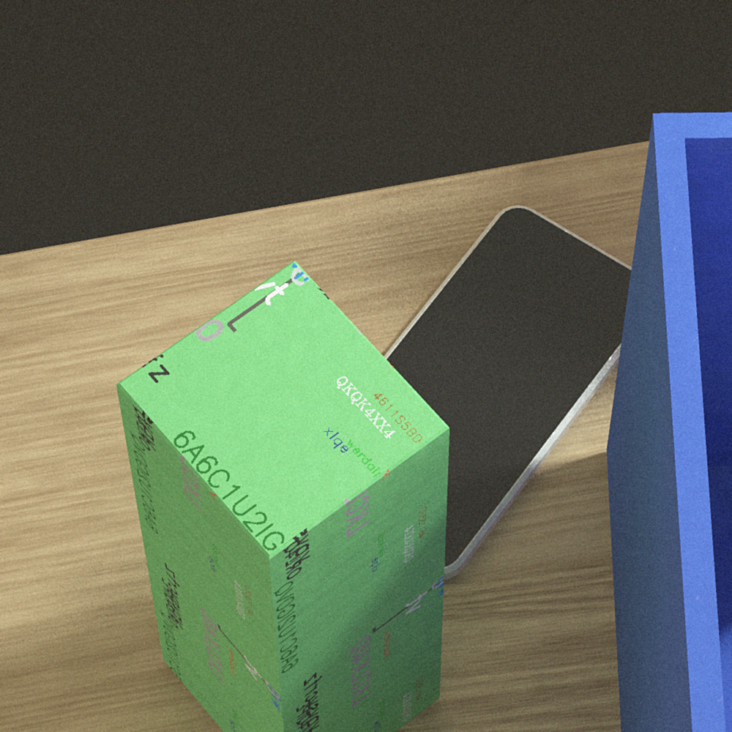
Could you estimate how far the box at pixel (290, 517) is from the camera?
846 mm
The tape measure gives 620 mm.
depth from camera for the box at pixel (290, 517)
620 mm
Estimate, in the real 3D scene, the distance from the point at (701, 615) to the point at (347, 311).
240 mm
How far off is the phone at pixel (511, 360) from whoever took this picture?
802 mm
